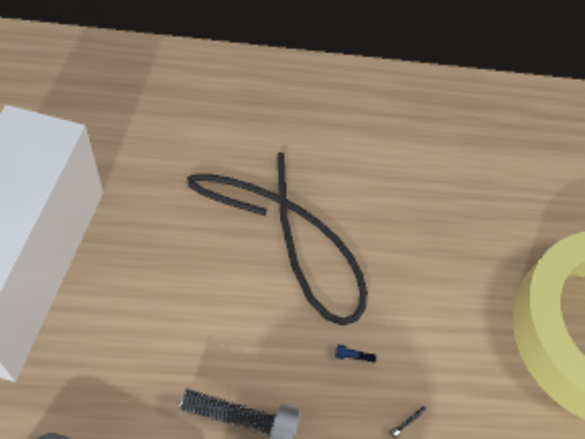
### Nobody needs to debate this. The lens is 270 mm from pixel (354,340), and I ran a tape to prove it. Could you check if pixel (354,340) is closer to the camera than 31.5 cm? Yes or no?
yes

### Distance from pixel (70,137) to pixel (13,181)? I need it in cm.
2.7 cm

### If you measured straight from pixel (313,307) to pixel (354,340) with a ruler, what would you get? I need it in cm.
2.2 cm

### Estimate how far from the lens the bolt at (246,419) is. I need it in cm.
23.7 cm

